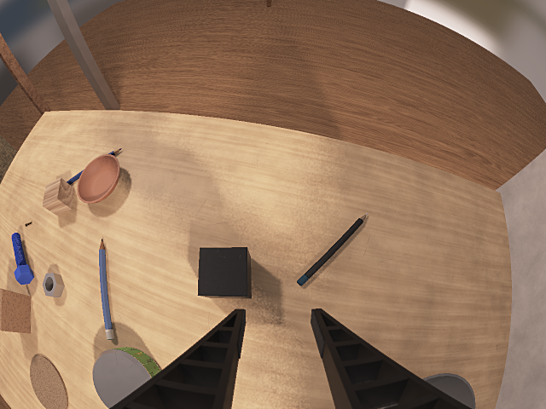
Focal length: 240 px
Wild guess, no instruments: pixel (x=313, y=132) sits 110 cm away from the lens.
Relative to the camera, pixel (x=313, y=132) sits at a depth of 114.6 cm.
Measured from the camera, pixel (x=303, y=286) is 24.1 cm away.
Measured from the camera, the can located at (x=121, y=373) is 16.1 cm away.
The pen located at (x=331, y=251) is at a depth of 25 cm.
